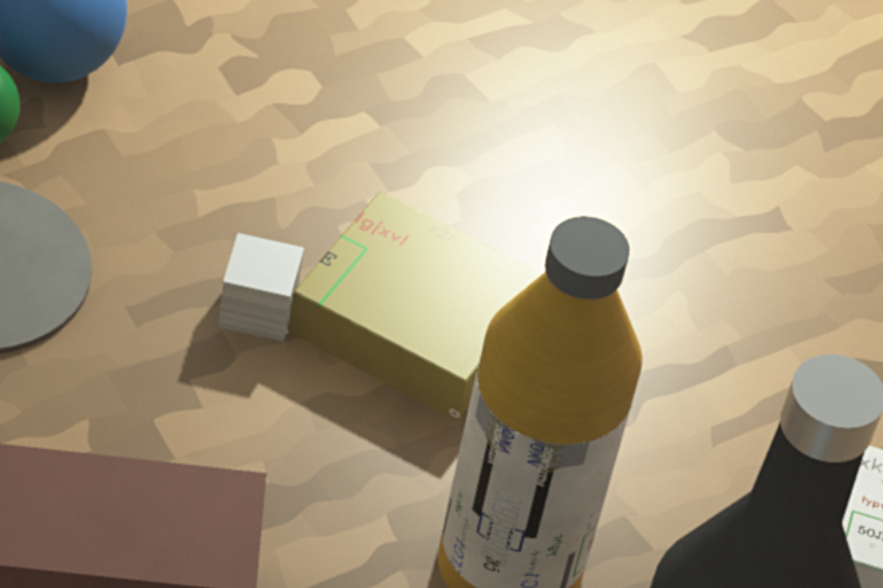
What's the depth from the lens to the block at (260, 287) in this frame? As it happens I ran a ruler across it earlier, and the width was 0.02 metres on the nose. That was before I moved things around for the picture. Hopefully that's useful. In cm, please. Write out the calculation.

True size = 2.0 cm, as given
Opposite edges: (224, 279), (290, 293)
Size in the image = sqrt((290 - 224)**2 + (293 - 279)**2) = 67 px
Focal length ~ 3080 px
Distance from the camera = focal length * true size / size in the image = 3080 * 2.0 / 67 = 91.9 cm
